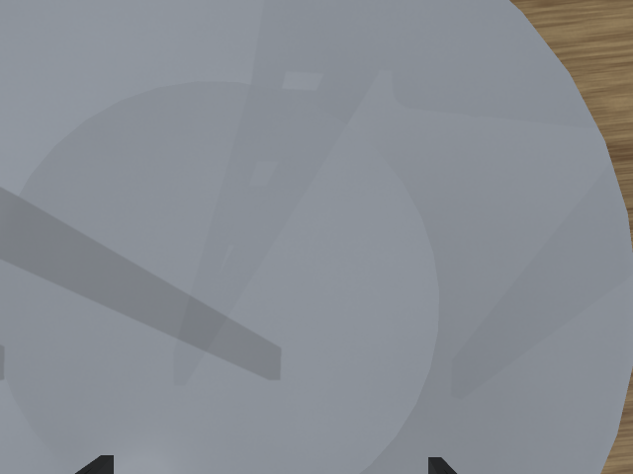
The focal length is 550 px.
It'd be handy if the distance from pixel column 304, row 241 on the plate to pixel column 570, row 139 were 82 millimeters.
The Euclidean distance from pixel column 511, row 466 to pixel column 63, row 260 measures 128 millimeters.
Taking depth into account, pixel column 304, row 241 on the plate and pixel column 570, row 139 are 70 millimeters apart.
